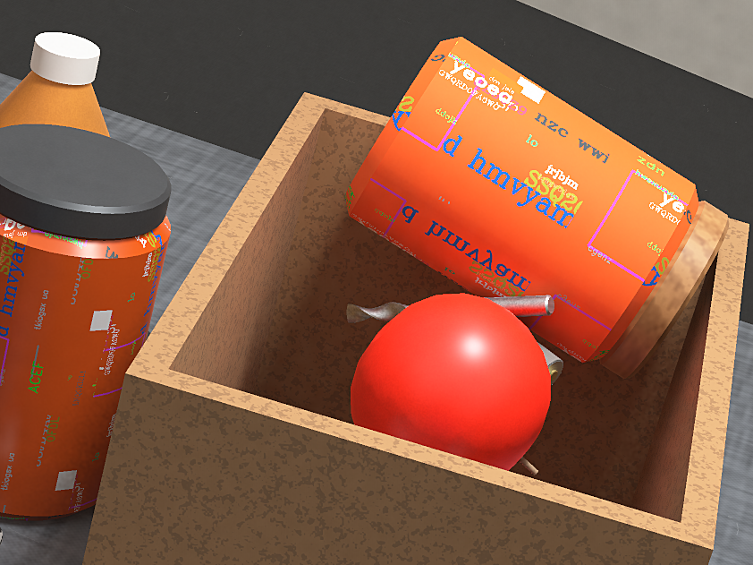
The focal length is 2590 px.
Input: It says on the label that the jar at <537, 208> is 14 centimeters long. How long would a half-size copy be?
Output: 7 centimeters
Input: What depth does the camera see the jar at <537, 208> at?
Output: 103.4 centimeters
